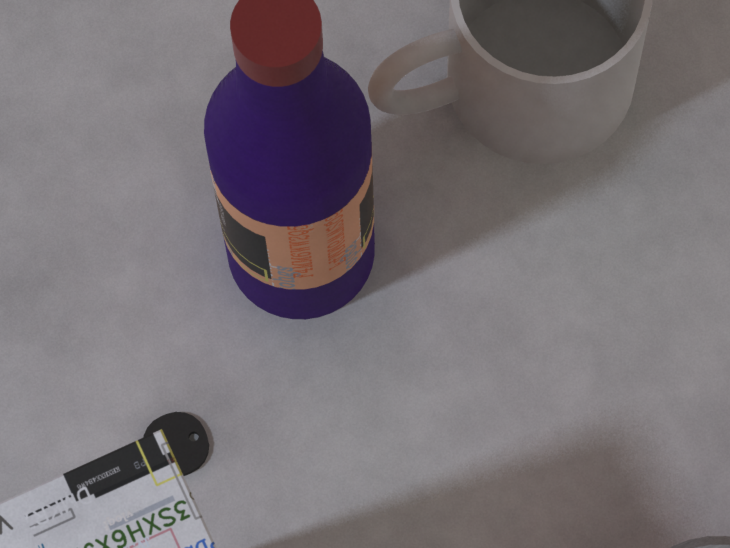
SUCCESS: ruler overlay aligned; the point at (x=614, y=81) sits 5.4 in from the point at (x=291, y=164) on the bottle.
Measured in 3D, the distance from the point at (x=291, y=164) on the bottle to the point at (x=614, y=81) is 5.4 in.
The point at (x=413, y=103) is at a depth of 36.2 in.
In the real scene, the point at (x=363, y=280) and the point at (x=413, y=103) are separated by 2.4 in, point to point.
